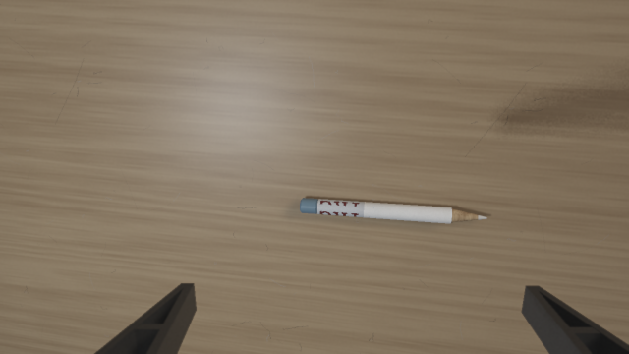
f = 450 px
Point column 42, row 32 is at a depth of 29.7 cm.
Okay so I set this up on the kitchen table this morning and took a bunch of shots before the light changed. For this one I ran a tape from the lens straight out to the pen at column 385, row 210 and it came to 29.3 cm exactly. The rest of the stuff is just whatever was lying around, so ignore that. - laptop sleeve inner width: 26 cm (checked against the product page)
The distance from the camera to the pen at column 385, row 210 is 29.3 cm.
